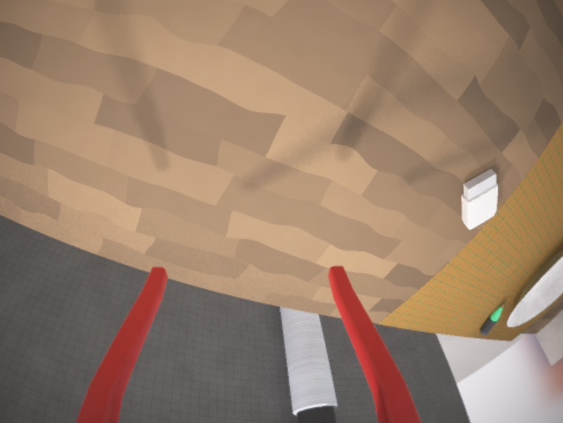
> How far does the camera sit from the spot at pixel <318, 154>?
About 172 millimeters
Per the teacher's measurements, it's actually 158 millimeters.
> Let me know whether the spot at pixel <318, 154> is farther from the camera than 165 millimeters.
No
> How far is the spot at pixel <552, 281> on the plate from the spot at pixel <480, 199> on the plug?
About 383 millimeters
